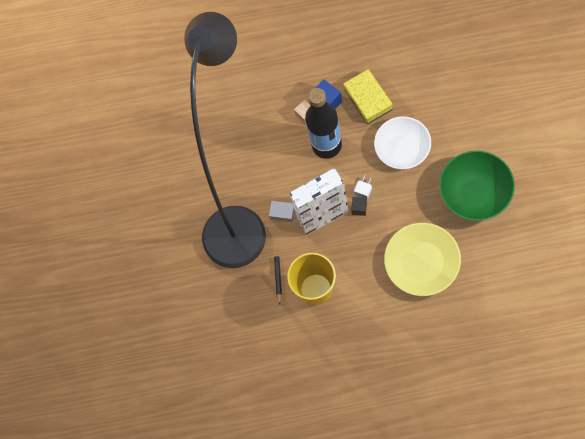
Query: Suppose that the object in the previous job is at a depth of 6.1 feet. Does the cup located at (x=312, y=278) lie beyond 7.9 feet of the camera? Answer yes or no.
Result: No
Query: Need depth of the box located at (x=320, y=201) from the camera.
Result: It's roughly 6.3 feet from the lens.
